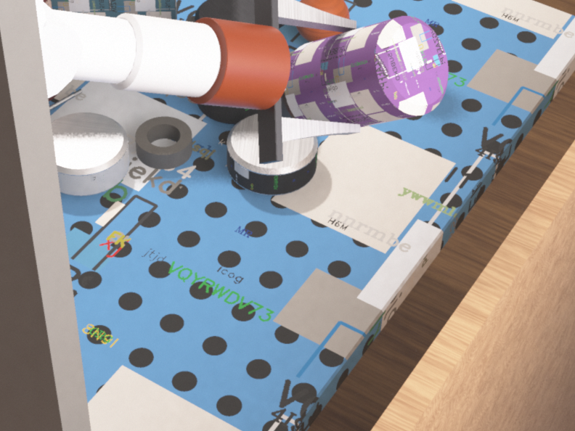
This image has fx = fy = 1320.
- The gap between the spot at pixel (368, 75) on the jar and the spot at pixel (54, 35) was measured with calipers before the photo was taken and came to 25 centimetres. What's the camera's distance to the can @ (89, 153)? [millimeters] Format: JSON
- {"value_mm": 1287}
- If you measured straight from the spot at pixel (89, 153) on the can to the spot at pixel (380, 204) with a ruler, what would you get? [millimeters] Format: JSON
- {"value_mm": 291}
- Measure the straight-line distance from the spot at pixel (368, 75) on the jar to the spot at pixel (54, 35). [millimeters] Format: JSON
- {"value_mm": 250}
